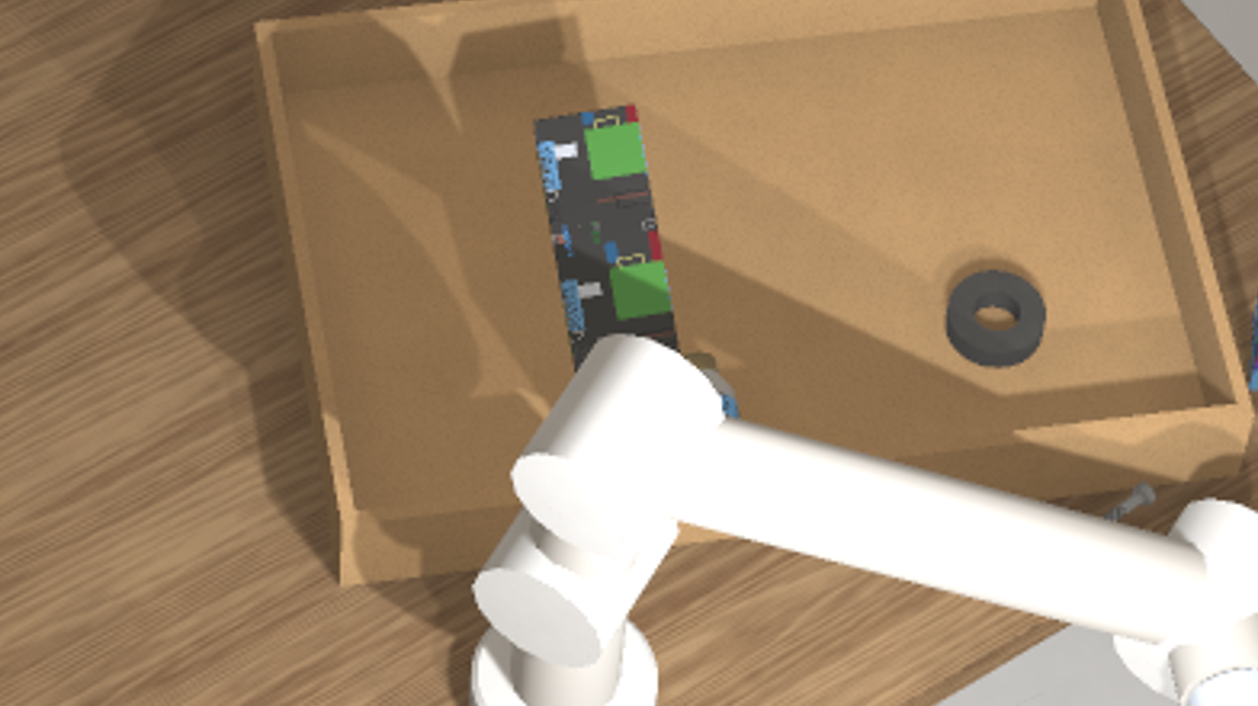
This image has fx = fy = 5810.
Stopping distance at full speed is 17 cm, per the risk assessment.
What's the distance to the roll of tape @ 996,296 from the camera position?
390 cm.
